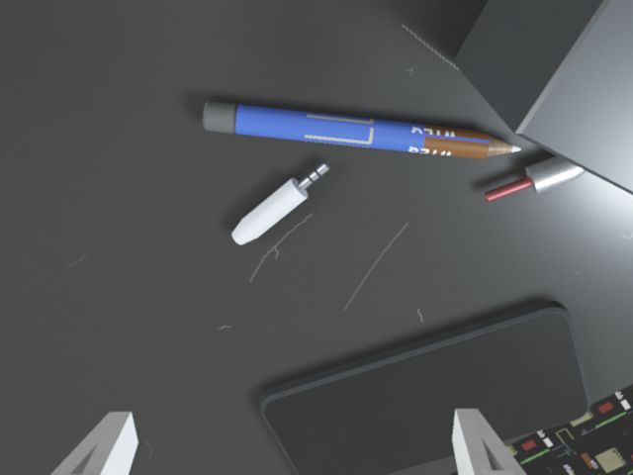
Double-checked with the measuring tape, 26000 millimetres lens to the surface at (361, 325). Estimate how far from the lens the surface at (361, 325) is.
Roughly 270 millimetres. The 26000 millimetres figure must have the wrong number or unit.
